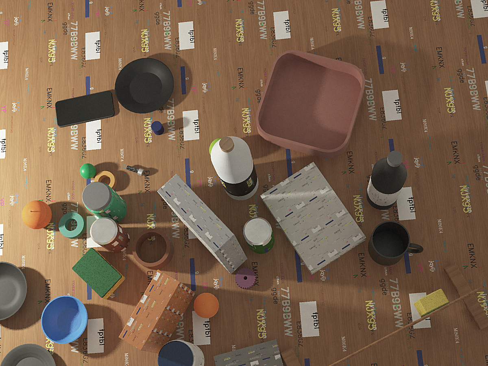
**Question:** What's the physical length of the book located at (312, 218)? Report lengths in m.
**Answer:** 0.23 m

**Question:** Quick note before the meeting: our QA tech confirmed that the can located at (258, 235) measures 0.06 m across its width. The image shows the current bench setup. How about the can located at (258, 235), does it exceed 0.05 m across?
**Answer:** yes

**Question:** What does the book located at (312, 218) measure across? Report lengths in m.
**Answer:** 0.15 m

